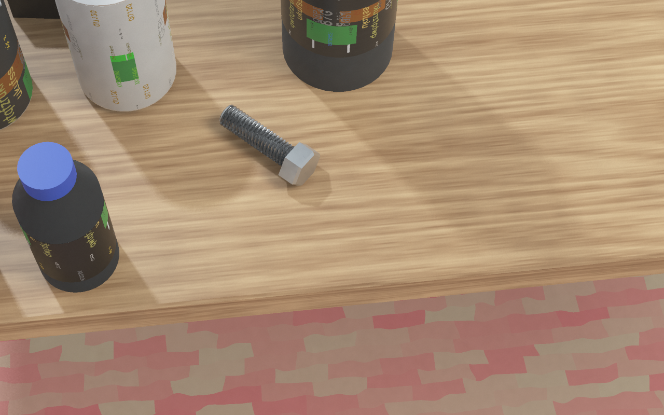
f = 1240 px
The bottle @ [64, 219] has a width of 4.9 centimetres.
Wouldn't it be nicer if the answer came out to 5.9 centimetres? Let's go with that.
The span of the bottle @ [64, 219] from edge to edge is 4.9 centimetres.
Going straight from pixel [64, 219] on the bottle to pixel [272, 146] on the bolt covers 15.8 centimetres.
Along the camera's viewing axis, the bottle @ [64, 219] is 68.7 centimetres out.
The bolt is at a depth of 79 centimetres.
